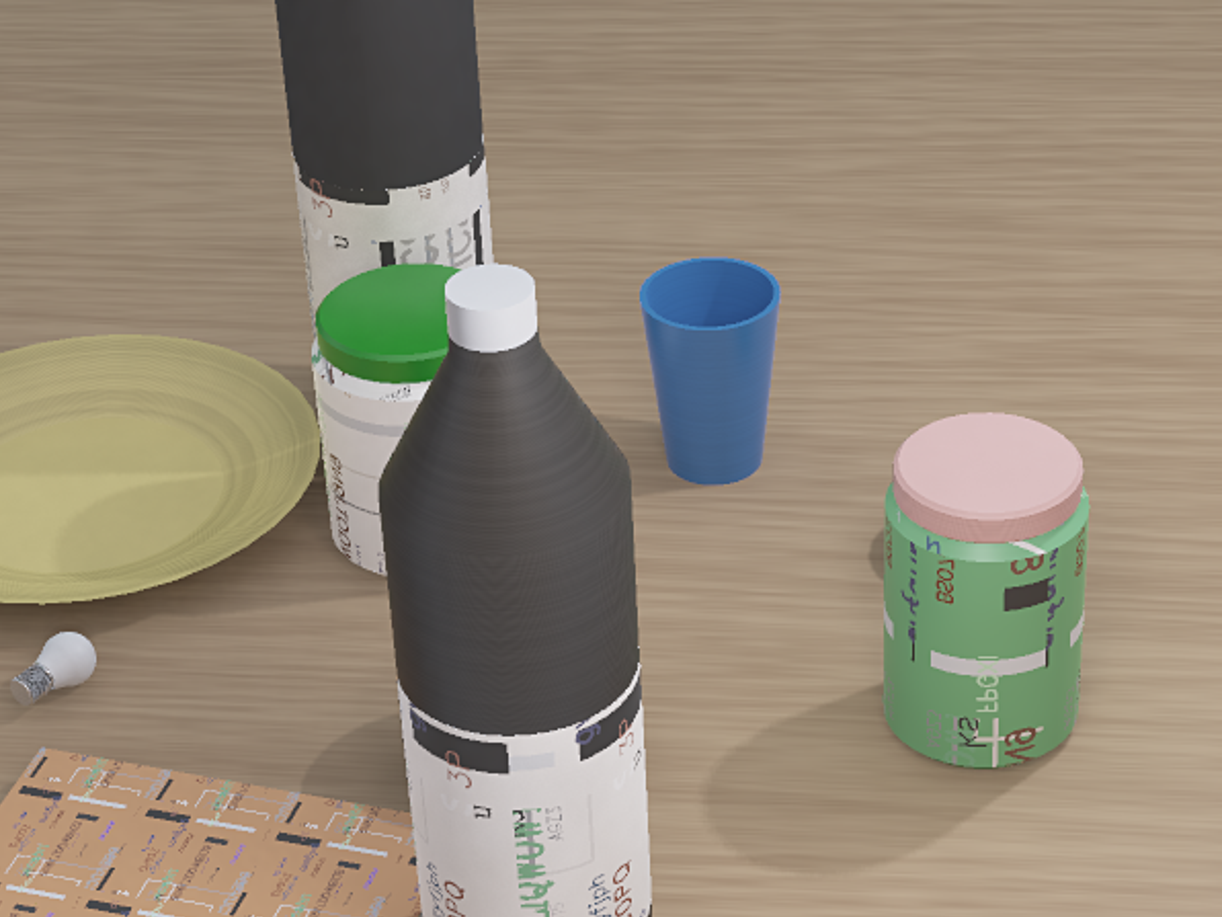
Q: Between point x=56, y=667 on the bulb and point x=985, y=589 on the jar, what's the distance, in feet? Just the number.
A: 1.3
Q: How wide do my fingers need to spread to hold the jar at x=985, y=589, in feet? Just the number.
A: 0.3
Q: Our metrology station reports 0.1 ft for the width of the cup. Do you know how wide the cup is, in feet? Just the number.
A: 0.1
